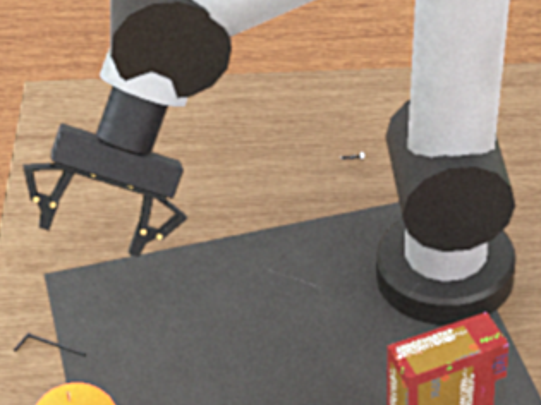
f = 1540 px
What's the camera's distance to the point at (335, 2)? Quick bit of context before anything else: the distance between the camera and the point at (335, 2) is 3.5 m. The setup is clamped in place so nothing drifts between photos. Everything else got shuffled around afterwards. 3.5 m
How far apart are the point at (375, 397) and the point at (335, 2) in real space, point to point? 2.09 m
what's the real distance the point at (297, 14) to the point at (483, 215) 2.03 m
